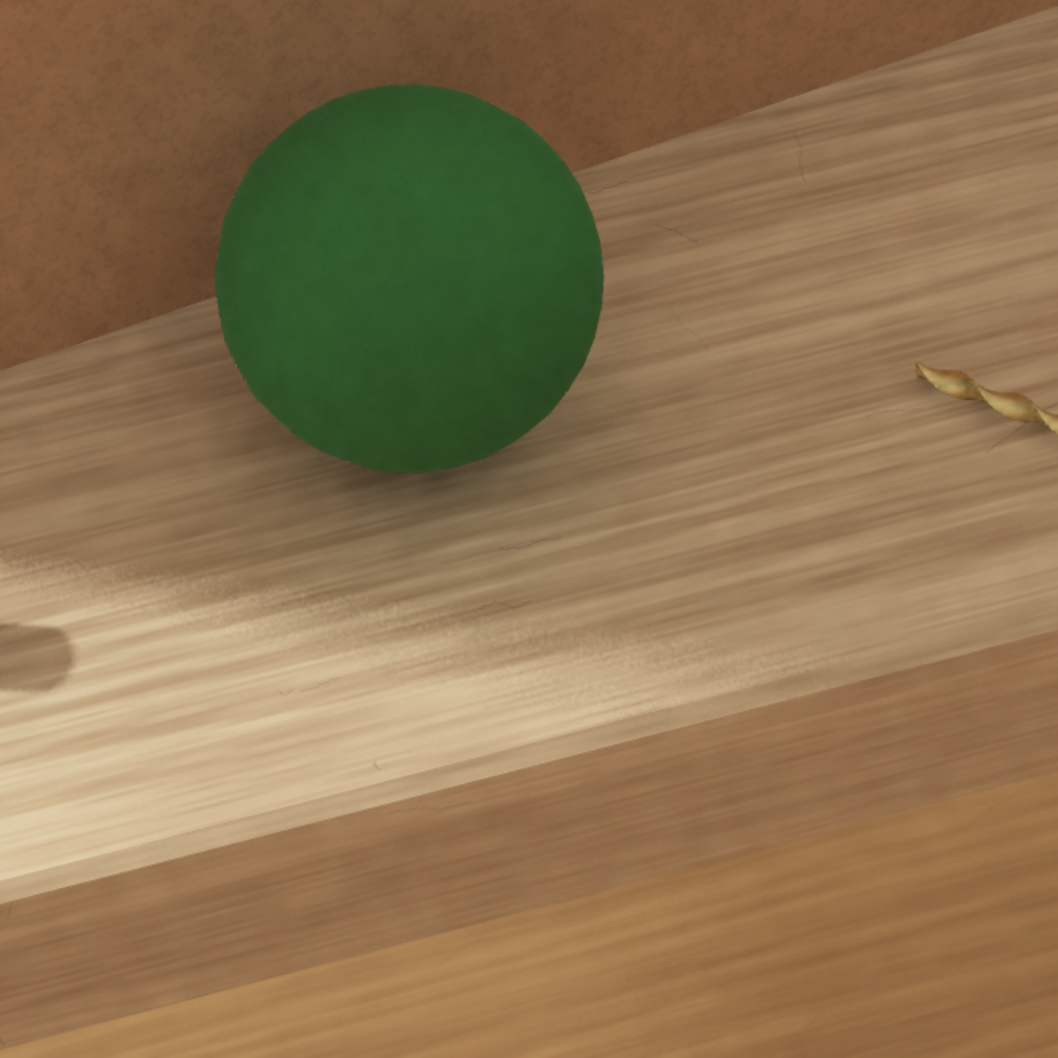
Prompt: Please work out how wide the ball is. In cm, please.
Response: About 5 cm

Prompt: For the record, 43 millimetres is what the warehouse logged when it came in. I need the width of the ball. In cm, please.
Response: 4.3 cm

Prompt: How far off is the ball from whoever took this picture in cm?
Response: About 76.2 cm

